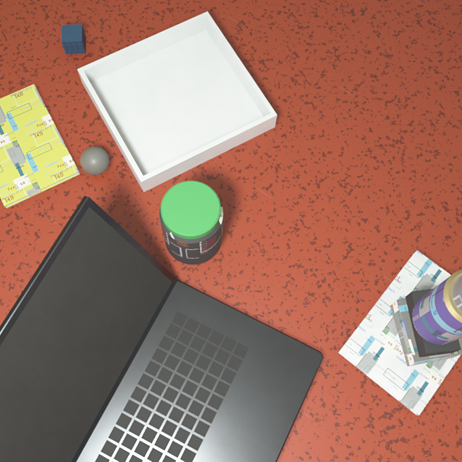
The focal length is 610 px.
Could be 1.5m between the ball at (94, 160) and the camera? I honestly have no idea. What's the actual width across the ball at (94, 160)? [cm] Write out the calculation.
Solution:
Distance ≈ 90.4 cm
Endpoints: (80, 160), (109, 160)
Size in the image = 109 - 80 = 29 px
Real size = distance * size in the image / focal length = 90.4 * 29 / 610 = 4.3 cm
